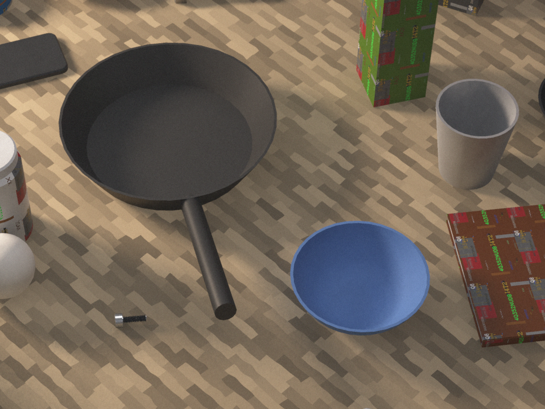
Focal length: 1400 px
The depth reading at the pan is 5.2 feet.
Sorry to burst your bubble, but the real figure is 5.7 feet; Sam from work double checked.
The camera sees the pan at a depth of 5.7 feet.
